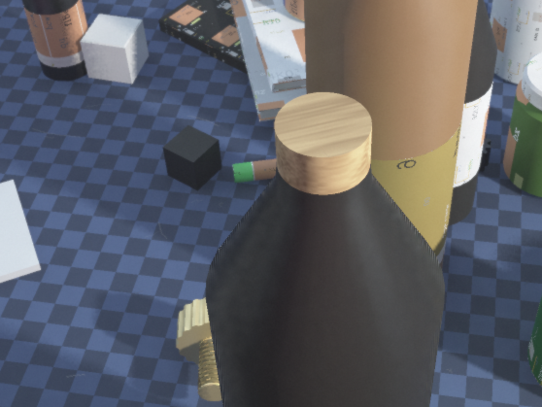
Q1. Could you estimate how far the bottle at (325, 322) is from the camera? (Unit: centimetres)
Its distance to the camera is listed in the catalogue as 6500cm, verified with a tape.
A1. I think there's been a mix-up: it looks like 30.7cm, not 6500cm.

